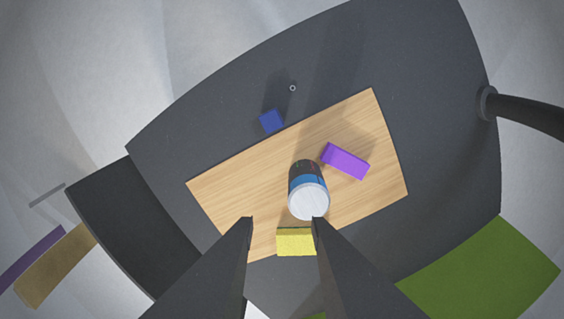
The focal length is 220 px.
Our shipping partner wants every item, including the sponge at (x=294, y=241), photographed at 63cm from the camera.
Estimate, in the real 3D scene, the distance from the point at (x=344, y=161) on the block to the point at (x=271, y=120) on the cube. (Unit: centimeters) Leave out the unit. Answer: 15.5
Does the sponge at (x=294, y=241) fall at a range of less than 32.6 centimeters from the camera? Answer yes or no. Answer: No
